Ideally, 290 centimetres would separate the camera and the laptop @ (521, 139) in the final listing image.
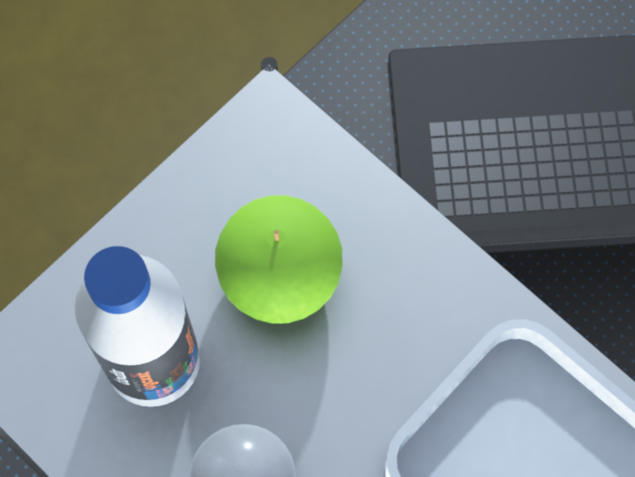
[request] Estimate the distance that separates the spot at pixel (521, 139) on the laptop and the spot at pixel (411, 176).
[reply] 13 centimetres
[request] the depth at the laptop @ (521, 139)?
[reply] 154.8 centimetres
